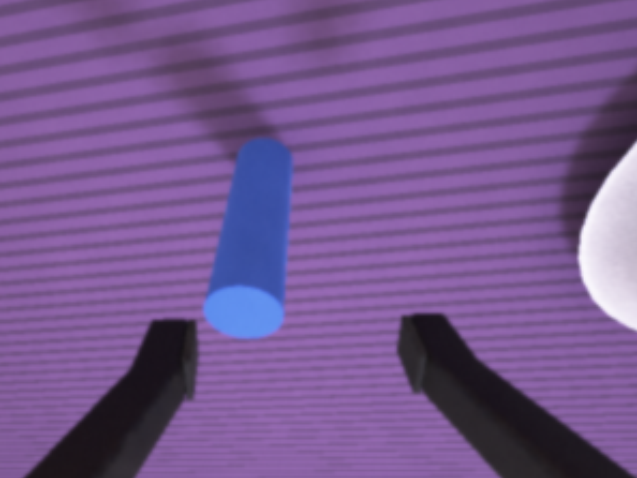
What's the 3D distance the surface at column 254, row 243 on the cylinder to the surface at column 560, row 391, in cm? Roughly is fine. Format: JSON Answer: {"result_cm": 23}
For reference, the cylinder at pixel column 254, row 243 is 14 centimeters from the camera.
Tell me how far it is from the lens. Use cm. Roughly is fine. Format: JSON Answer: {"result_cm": 14}
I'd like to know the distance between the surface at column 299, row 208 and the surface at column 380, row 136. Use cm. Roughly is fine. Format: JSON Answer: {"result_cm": 5}
